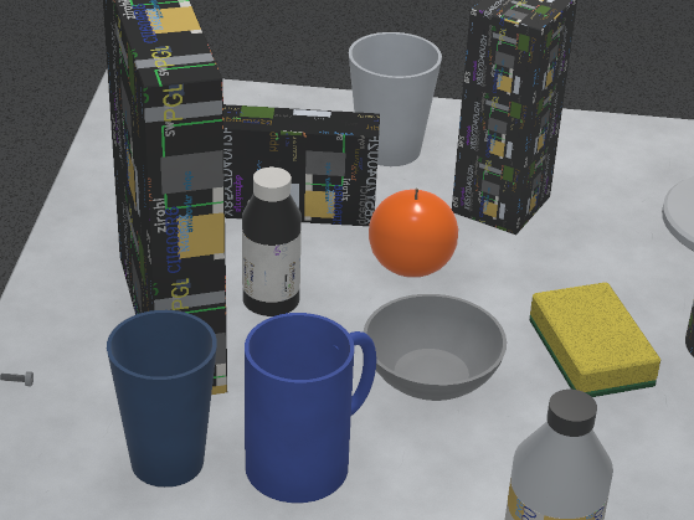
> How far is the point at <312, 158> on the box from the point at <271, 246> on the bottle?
roughly 13.9 cm
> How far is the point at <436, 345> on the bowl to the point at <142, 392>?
roughly 29.1 cm
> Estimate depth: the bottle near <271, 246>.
roughly 125.5 cm
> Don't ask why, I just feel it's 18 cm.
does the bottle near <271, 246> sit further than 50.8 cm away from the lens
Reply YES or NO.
YES
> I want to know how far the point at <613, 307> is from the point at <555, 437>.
roughly 32.6 cm
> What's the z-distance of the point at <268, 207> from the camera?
roughly 124.3 cm
